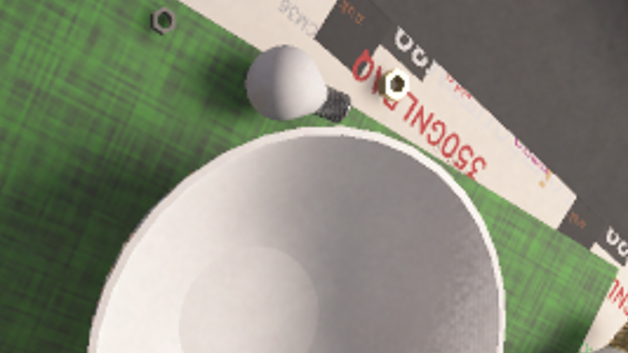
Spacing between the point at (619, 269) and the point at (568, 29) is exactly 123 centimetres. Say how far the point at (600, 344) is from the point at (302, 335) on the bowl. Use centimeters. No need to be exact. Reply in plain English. Straight-line distance, the point at (302, 335) on the bowl to the point at (600, 344): 29 centimetres.
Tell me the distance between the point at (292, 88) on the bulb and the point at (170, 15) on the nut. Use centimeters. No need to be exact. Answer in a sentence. The direct distance between the point at (292, 88) on the bulb and the point at (170, 15) on the nut works out to 8 centimetres.
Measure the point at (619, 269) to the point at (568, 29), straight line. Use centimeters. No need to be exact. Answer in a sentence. As the crow flies, the point at (619, 269) to the point at (568, 29) is 123 centimetres.
